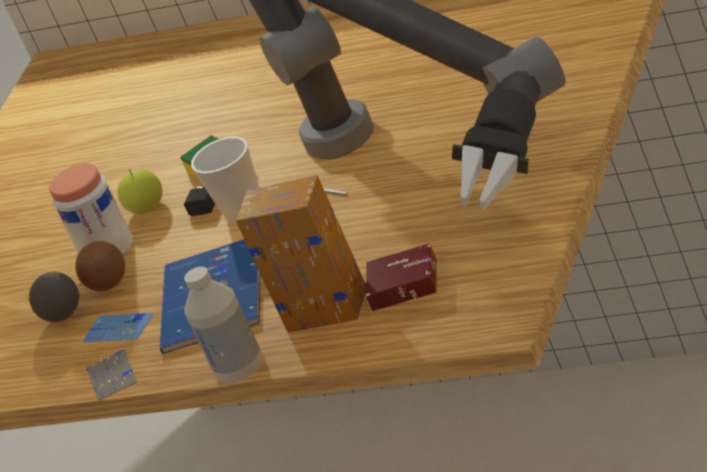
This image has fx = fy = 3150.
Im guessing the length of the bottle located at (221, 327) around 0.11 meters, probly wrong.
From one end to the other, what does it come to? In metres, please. 0.15 meters, roughly.
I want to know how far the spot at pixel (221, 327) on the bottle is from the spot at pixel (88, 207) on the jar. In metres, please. 0.41 meters
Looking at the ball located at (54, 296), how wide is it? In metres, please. 0.06 meters
